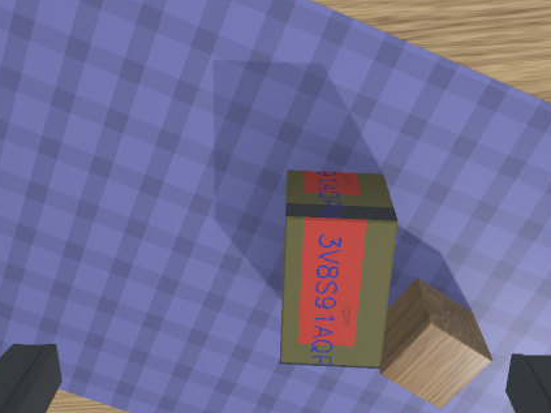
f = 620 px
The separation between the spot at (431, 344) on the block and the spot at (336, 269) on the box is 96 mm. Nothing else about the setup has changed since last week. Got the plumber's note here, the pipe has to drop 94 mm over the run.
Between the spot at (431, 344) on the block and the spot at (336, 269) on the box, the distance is 96 mm.
